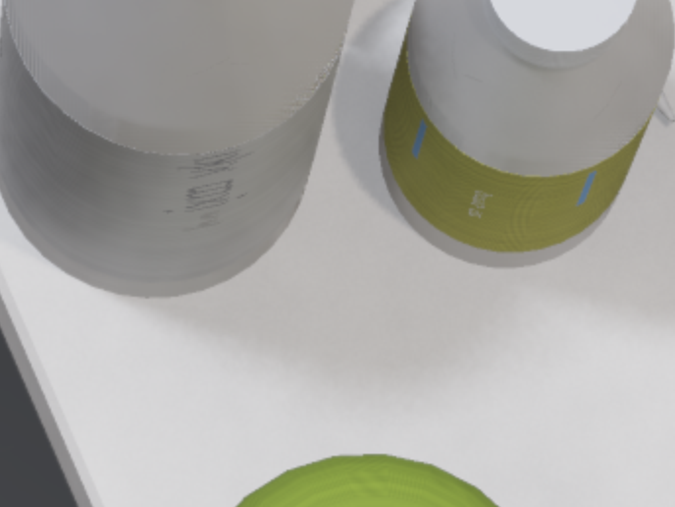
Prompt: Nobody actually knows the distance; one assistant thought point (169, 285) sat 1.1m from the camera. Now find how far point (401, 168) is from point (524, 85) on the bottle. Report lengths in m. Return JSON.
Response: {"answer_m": 0.1}

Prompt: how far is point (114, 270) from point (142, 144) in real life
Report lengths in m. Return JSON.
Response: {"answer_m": 0.1}

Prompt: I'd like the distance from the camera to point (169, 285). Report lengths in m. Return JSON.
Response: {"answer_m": 1.7}

